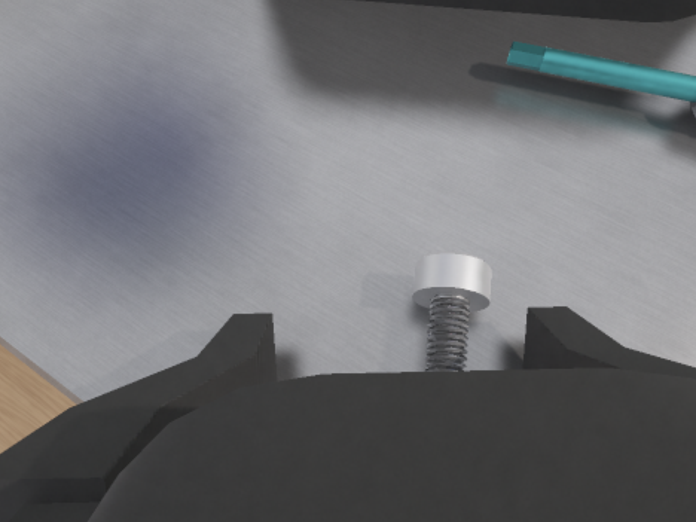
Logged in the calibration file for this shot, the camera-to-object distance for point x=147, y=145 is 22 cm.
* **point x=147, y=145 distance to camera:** 22 cm
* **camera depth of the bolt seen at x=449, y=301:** 17 cm
